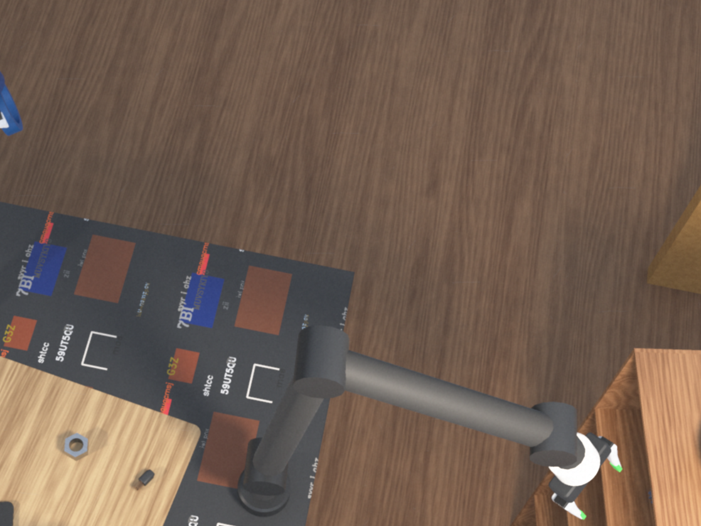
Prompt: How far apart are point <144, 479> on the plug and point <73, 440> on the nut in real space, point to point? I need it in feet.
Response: Approximately 0.5 feet.

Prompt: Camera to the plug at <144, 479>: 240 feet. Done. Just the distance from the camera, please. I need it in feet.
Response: It looks closer to 7.1 feet, so I'd double-check that 240 feet.

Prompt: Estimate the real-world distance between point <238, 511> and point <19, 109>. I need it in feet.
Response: Approximately 5.6 feet.

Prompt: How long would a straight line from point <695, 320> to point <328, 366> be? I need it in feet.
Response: Approximately 6.4 feet.

